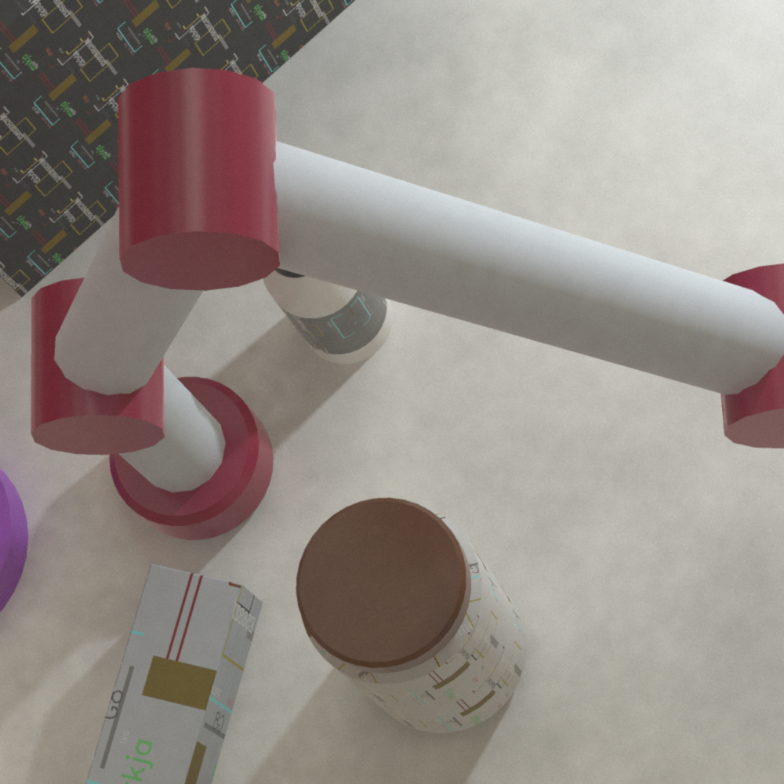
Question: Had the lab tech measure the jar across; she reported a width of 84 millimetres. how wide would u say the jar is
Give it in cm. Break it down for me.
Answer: True size = 8.4 cm (given)
Answer: 8.4 cm
